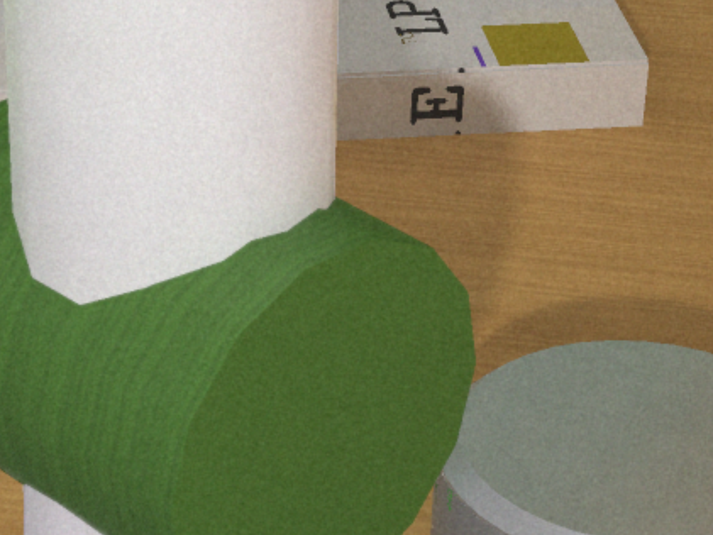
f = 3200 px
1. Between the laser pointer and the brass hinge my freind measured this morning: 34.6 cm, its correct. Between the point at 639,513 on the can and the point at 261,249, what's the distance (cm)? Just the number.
16.2
